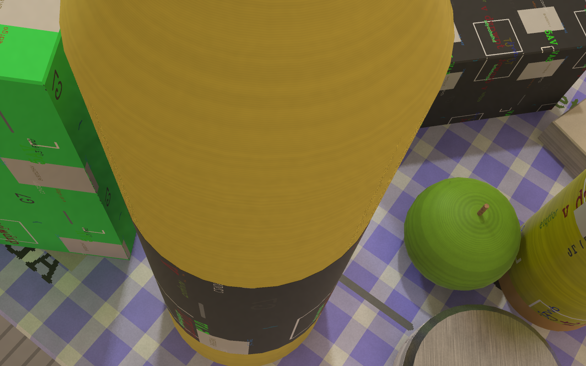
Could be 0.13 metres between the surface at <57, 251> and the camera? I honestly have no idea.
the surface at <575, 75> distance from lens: 0.381 metres.
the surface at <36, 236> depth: 0.328 metres.
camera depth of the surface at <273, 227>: 0.144 metres.
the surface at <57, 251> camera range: 0.347 metres.
